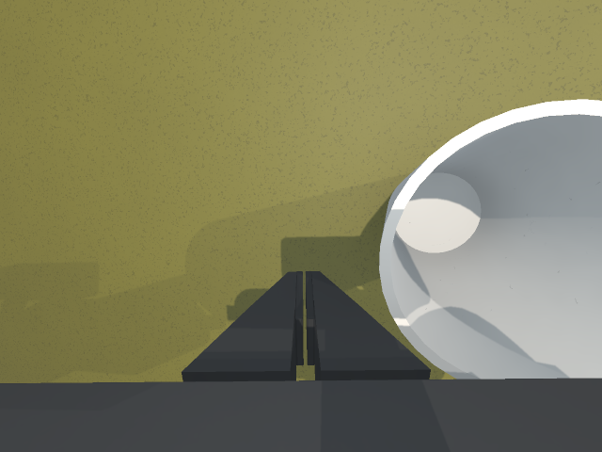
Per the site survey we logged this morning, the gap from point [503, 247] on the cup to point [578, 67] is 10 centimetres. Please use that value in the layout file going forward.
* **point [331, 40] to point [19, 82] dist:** 24.9 centimetres
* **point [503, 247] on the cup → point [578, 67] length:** 10 centimetres
